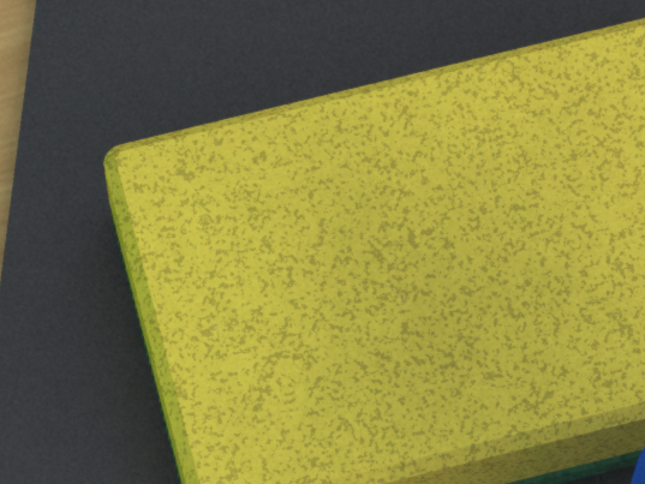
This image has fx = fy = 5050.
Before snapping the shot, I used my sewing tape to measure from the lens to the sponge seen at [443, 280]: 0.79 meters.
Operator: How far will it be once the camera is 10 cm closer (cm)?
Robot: 69
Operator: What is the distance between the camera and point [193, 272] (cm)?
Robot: 79.1
